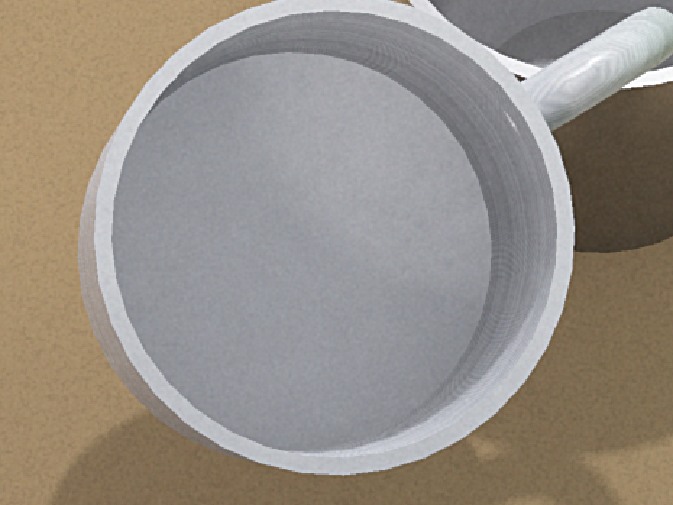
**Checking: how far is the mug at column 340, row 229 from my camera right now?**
30.6 in.

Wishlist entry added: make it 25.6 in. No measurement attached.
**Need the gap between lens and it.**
30.6 in.

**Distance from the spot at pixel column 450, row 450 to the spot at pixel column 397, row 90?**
3.3 in.

